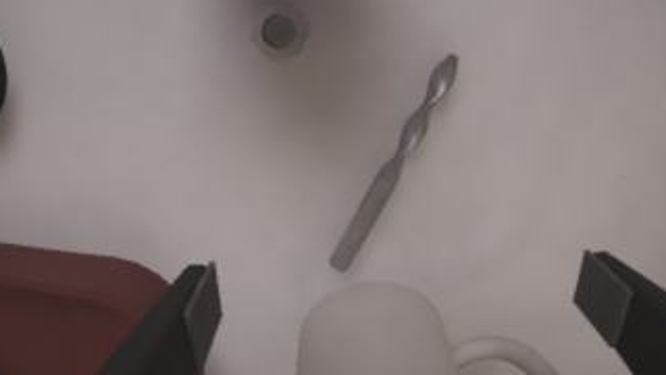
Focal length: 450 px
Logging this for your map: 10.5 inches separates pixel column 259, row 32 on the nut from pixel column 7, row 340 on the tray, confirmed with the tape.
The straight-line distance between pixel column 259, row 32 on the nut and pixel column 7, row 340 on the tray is 10.5 inches.
